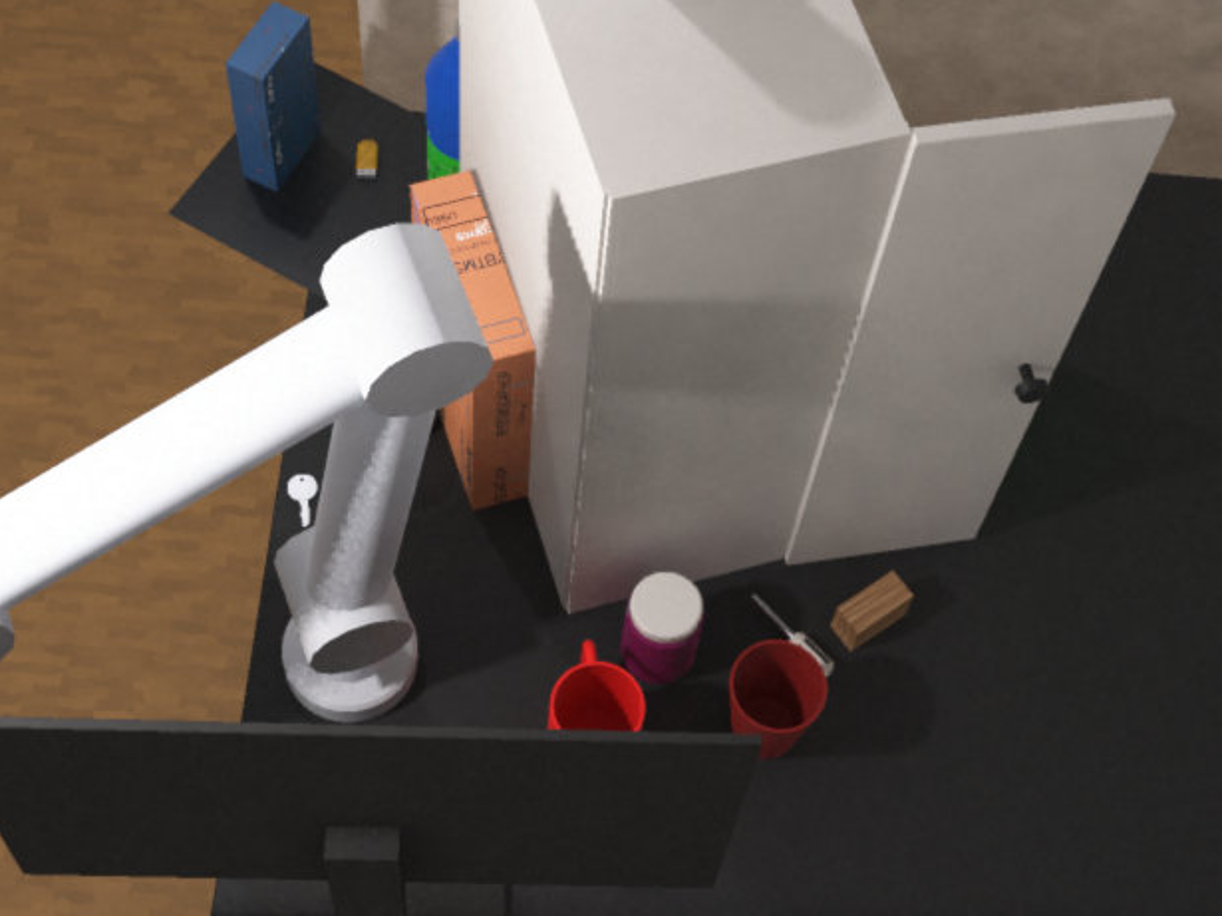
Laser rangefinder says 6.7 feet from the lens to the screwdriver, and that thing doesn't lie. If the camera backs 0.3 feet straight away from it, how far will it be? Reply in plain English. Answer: That comes to 7 feet.
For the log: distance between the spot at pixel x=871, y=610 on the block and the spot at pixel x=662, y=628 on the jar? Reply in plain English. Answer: It comes to 0.7 feet.
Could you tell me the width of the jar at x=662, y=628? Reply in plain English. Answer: 0.2 feet
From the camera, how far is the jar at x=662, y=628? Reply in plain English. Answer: That's 6.4 feet.
